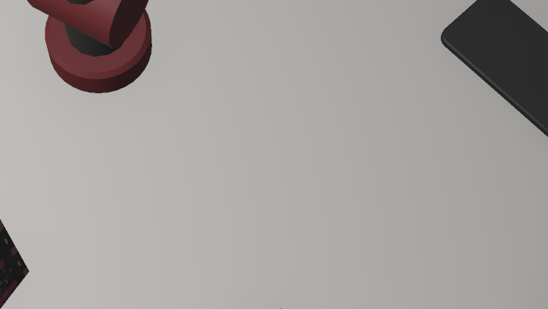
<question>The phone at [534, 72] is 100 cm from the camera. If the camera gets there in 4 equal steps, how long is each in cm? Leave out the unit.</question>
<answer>25</answer>
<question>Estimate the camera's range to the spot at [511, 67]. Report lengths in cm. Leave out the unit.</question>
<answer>100</answer>
